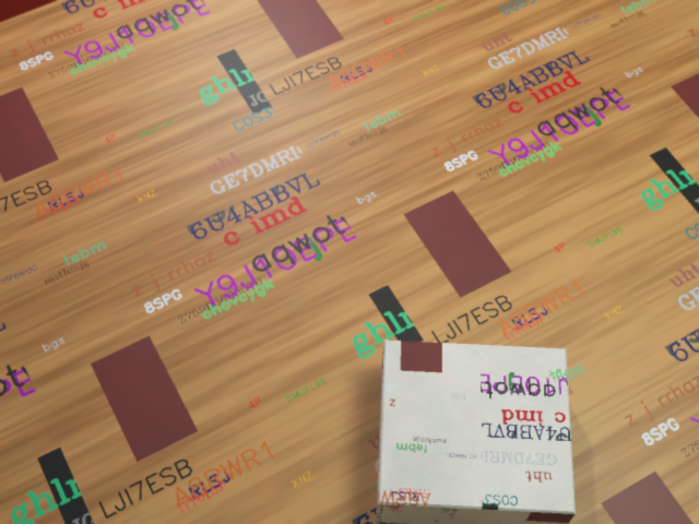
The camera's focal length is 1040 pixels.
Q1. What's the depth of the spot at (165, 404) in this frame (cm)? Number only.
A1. 47.3

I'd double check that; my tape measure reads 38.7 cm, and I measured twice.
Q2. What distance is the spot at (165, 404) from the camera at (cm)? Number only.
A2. 38.7

